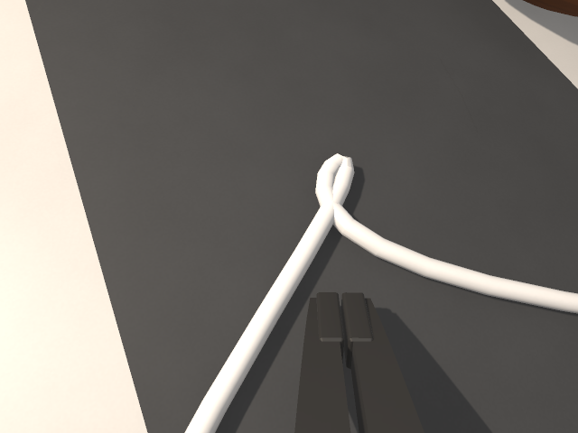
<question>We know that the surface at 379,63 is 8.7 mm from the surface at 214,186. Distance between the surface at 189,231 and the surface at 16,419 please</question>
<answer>About 5.5 centimetres apart.</answer>
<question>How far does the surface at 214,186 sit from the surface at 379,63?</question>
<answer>8.7 mm can't be right. It looks like about 8.7 centimetres.</answer>
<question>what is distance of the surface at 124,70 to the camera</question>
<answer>13.3 centimetres from the camera.</answer>
